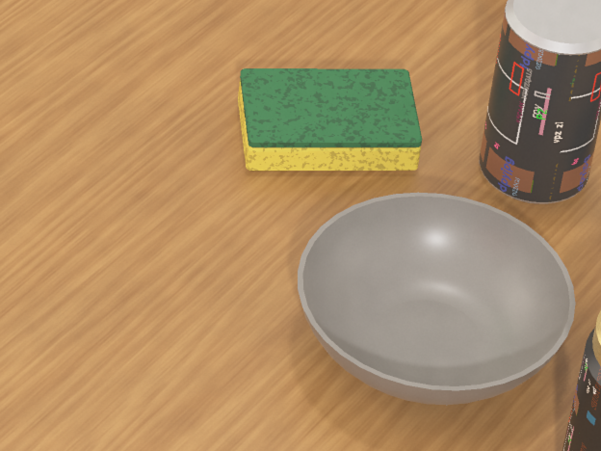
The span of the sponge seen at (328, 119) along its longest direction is 0.1 m.
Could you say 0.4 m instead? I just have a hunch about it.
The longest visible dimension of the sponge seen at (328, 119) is 0.1 m.
